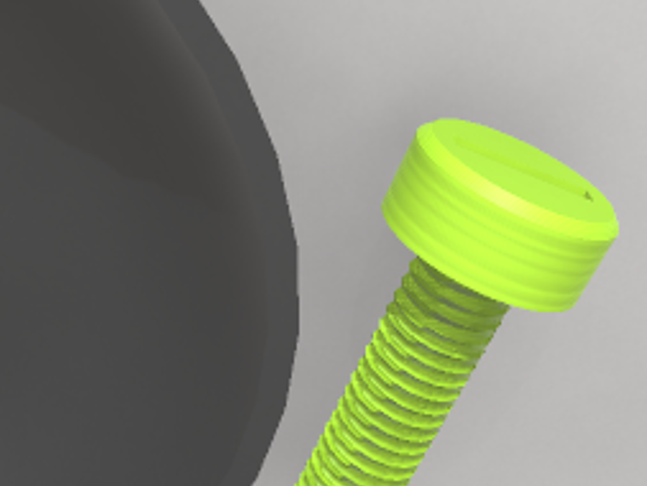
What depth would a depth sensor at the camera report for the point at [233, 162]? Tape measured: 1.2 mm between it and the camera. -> About 91 mm, going by the photo. Is 1.2 mm a typo?
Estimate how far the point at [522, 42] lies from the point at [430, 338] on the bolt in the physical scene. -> 33 mm
